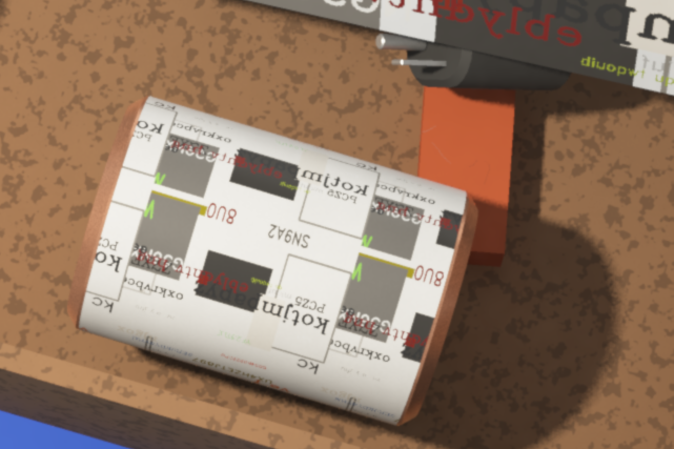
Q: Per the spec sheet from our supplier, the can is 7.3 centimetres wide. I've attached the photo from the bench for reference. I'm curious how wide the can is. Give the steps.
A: Real size ≈ 7.3 cm (as stated)
Answer: 7.3 cm
